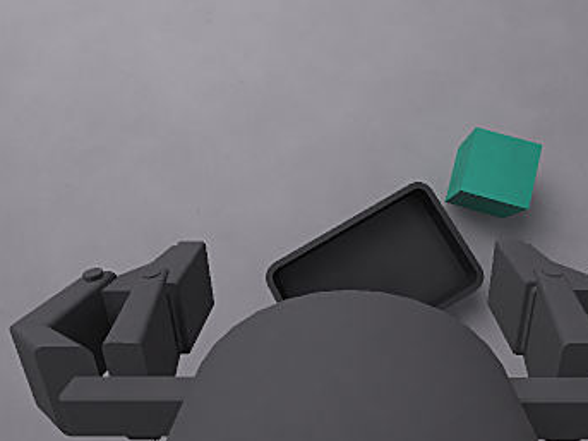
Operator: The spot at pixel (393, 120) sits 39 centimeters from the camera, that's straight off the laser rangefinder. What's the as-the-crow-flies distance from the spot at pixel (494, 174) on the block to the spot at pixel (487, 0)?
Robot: It comes to 20.1 centimeters.
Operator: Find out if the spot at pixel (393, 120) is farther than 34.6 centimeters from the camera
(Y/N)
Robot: Y
